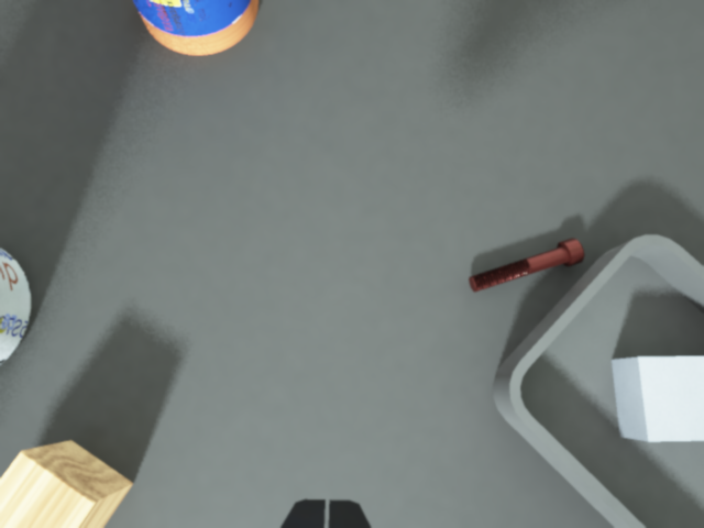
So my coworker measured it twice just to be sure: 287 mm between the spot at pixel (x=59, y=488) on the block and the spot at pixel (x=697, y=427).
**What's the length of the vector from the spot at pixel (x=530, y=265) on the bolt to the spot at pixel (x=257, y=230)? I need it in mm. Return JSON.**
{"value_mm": 148}

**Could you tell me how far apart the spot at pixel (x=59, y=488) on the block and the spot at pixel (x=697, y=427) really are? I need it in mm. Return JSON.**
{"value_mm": 287}

